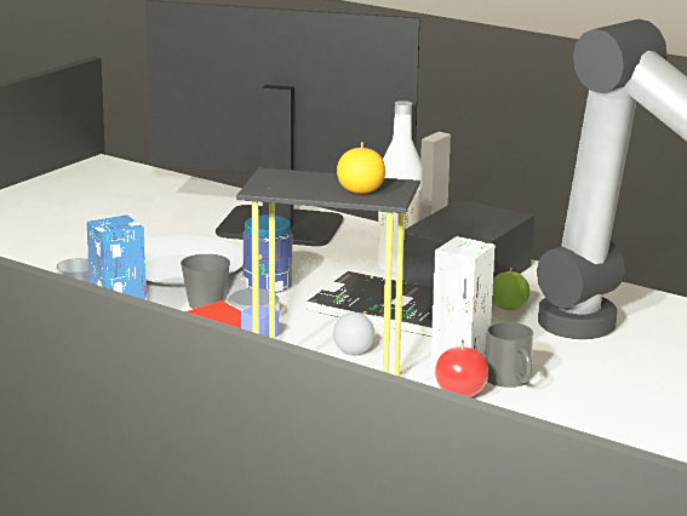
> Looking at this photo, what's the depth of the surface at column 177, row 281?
2.9 metres
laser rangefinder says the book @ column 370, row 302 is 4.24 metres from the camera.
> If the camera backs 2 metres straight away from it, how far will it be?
6.24 metres
